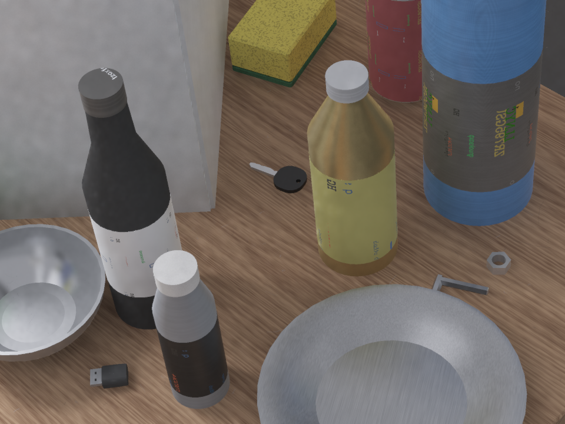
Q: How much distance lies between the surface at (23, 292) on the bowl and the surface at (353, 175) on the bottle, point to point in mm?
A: 287 mm.
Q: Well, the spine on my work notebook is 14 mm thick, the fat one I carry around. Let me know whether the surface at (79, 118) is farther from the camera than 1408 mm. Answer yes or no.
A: No.
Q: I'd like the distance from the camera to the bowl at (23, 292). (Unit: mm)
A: 1124 mm.
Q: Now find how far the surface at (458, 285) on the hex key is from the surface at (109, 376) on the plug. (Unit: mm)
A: 273 mm.
